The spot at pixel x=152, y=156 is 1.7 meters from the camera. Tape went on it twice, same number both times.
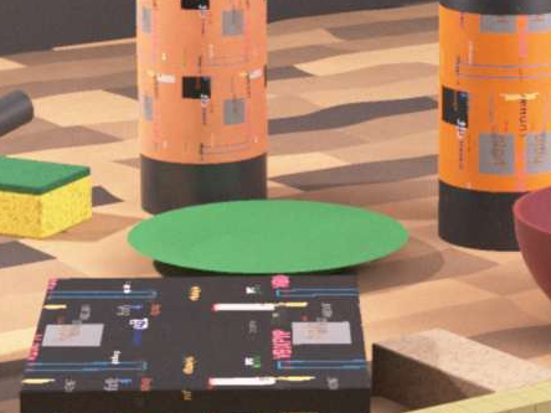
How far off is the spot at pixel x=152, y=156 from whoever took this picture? 1.7 meters
